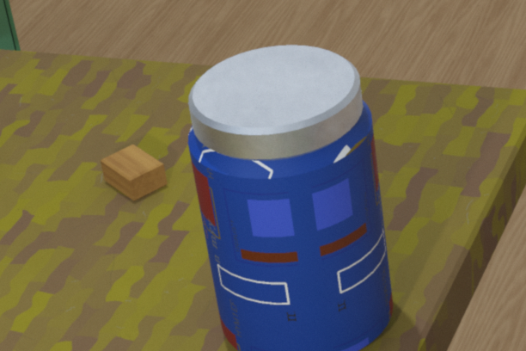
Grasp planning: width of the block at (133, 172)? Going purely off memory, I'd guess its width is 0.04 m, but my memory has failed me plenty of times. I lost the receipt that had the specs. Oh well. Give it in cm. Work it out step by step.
Depth ≈ 85.4 cm
Edges: (110, 184), (157, 160)
Size in pixels = √((157 - 110)² + (184 - 160)²) = 53 px
Focal length ≈ 1720 px
Actual size = depth · size in pixels / focal length = 85.4 · 53 / 1720 = 2.6 cm
